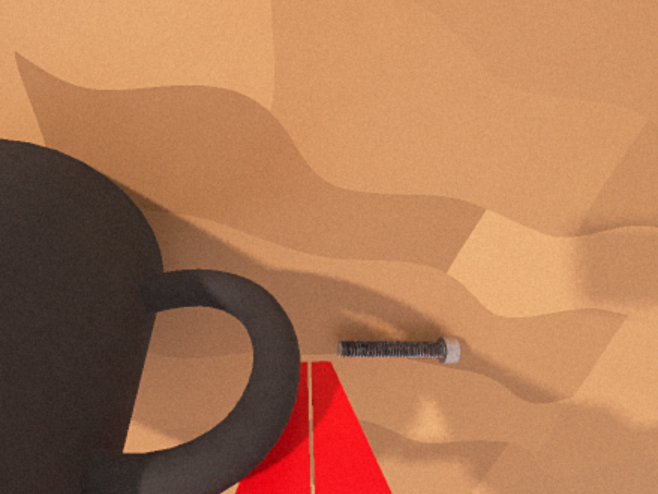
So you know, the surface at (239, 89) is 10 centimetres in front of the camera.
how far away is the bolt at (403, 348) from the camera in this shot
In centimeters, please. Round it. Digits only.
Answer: 13
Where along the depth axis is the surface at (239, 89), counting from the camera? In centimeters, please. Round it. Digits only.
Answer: 10
